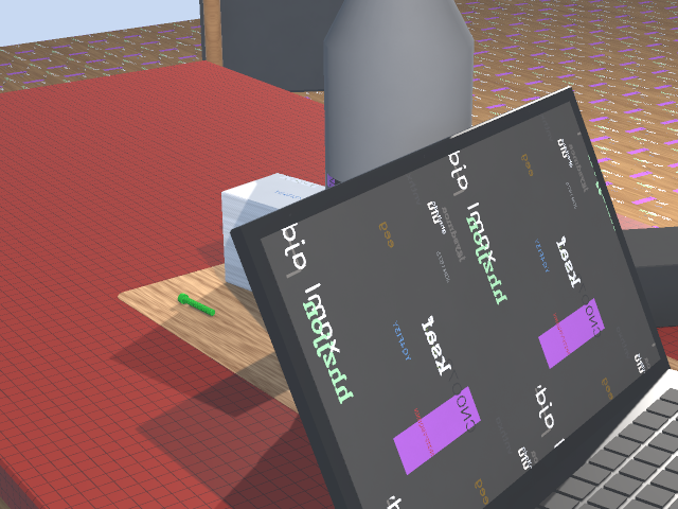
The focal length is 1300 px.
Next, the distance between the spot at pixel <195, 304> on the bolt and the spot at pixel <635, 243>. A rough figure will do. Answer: 33 centimeters
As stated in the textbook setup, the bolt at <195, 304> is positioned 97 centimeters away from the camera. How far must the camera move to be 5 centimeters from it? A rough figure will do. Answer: 92 centimeters
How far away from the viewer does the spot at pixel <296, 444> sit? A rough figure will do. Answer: 79 centimeters
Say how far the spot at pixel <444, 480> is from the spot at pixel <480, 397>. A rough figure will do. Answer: 6 centimeters
